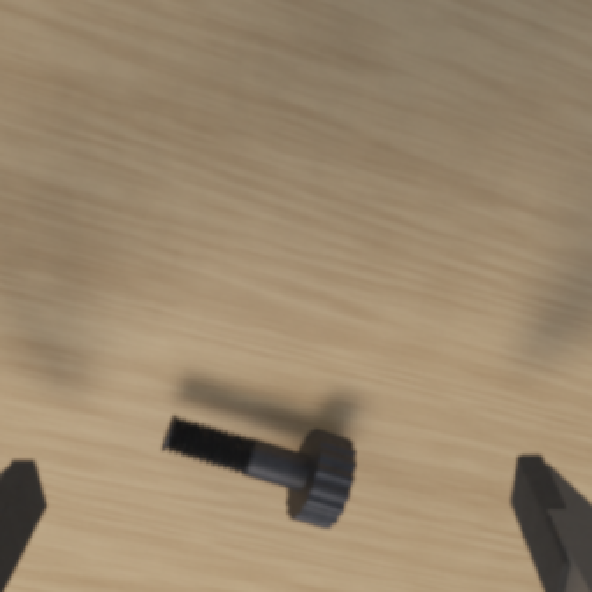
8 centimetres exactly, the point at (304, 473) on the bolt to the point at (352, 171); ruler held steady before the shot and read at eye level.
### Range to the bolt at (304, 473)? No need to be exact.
17 centimetres

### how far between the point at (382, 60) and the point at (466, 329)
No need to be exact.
7 centimetres

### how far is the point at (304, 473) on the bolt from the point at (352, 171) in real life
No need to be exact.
8 centimetres

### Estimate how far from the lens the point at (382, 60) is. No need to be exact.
14 centimetres

